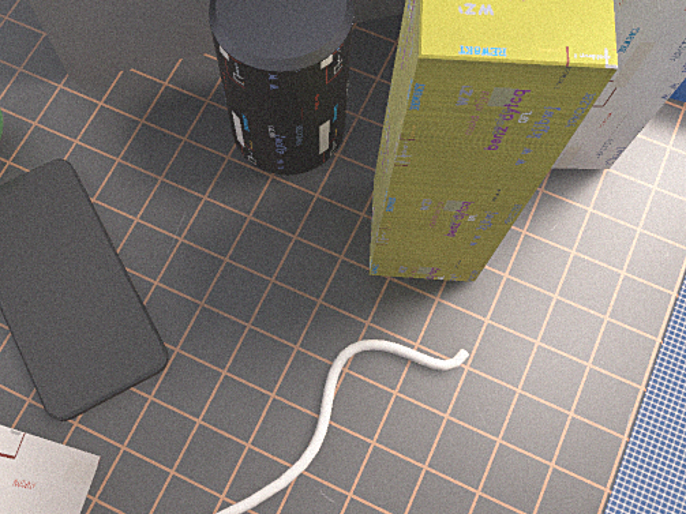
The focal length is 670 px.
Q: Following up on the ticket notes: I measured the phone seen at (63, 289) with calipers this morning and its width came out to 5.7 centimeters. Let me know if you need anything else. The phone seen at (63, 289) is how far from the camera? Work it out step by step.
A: Real span = 5.7 cm (given)
Endpoints: (4, 317), (120, 259)
Span in pixels = √((120 − 4)² + (317 − 259)²) = 130 px
Depth = focal length × real span ÷ span in pixels = 670 × 5.7 ÷ 130 = 29.4 cm
